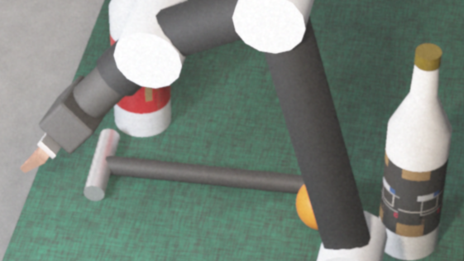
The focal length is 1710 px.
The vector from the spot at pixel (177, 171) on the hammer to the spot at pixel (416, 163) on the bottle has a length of 0.35 m.
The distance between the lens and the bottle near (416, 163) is 2.02 m.
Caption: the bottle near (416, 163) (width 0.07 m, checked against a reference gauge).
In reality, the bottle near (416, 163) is 0.07 m wide.
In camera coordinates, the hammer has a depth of 2.1 m.
